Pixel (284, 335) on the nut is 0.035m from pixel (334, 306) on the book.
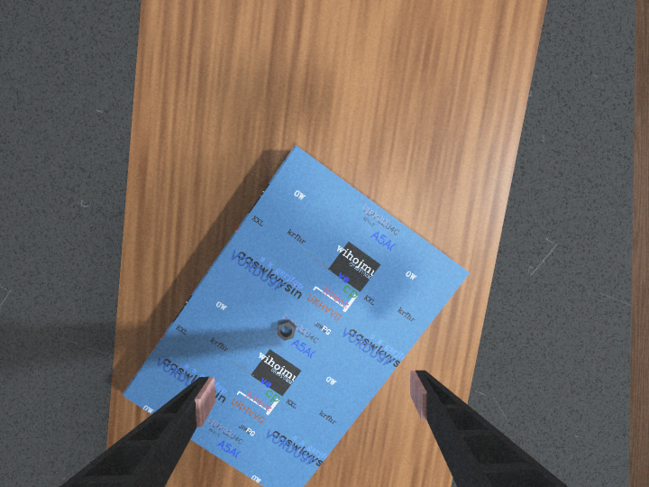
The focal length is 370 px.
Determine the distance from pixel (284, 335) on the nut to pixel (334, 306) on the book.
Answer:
0.035m
